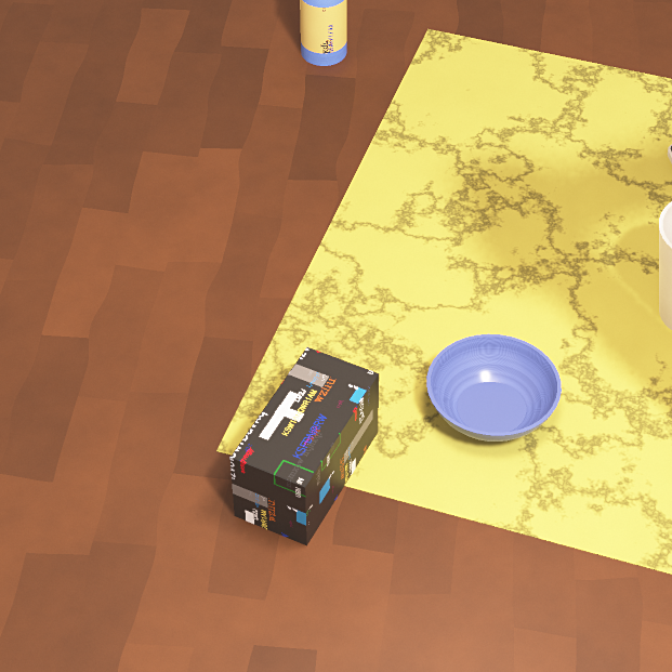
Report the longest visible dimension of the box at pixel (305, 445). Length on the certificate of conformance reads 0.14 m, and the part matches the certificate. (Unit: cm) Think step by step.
Real size = 14.0 cm, as given
So the length is 14.0 cm.
